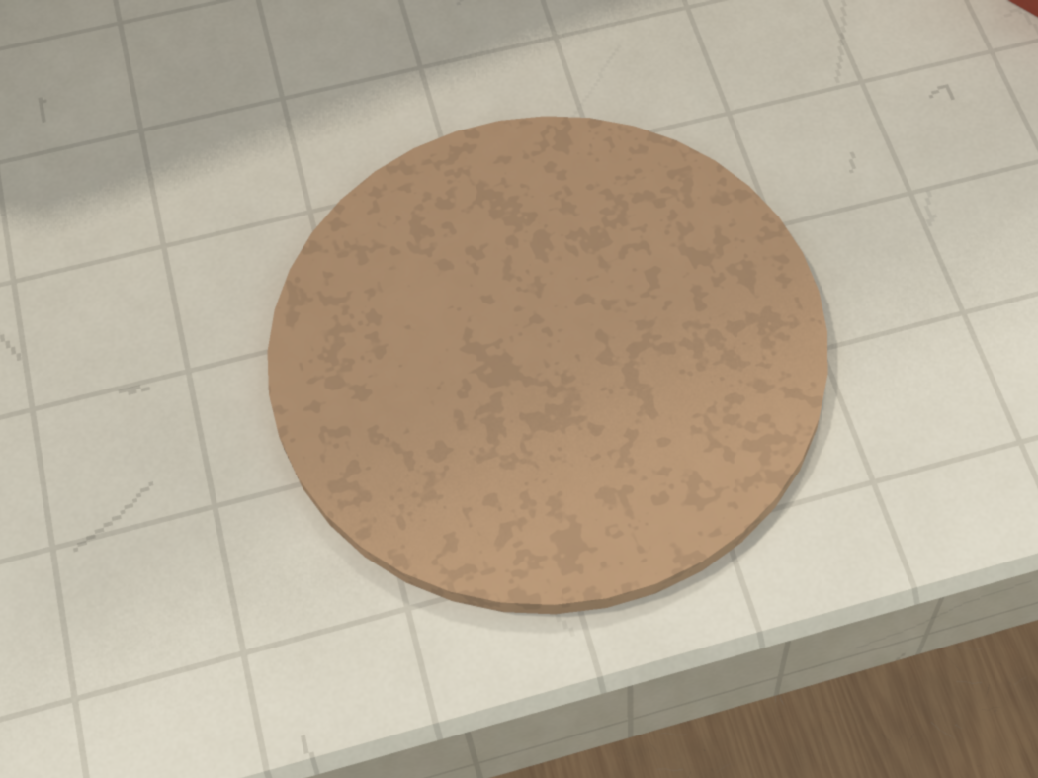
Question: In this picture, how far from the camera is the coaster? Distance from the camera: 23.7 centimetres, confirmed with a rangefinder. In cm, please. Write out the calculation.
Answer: Depth = 23.7 cm, as given
So the depth is 23.7 cm.
